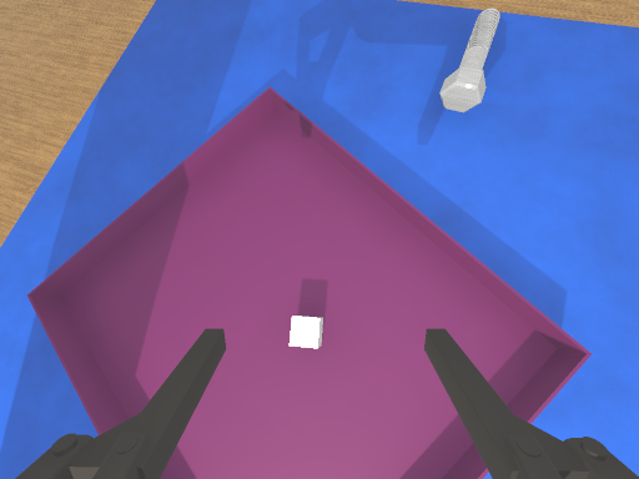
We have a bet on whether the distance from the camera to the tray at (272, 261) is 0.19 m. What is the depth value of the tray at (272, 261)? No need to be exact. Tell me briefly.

The camera is 0.24 m from the tray at (272, 261).

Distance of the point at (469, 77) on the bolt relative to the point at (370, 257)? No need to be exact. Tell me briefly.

0.17 m

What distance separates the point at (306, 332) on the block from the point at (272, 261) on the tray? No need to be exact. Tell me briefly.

About 0.07 m apart.

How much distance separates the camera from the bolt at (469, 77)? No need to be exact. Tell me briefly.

The bolt at (469, 77) sits about 0.23 m away.

